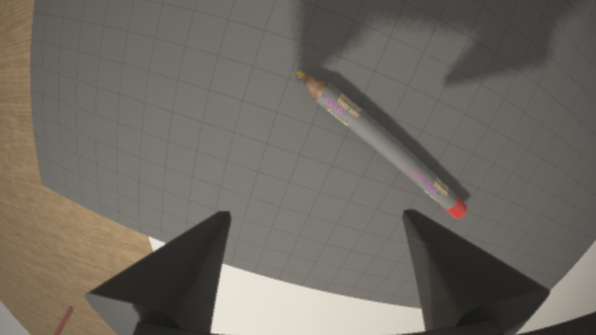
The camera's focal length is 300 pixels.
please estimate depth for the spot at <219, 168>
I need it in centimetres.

17.8

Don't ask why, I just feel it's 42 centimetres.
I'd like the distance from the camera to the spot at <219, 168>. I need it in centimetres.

17.8

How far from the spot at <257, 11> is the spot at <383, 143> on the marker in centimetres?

9.4

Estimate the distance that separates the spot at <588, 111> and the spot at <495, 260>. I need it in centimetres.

17.8

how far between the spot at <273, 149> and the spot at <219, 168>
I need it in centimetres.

3.7

